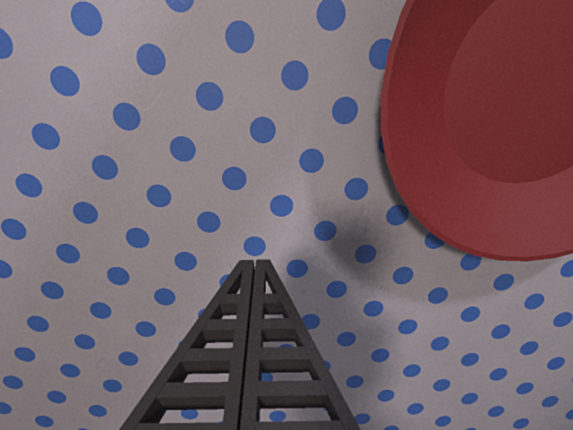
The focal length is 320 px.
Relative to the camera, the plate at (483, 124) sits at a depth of 16.3 centimetres.
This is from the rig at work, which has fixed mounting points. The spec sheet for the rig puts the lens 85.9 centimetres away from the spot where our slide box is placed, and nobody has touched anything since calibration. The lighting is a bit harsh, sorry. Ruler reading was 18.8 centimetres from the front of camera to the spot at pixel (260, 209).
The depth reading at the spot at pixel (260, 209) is 18.8 centimetres.
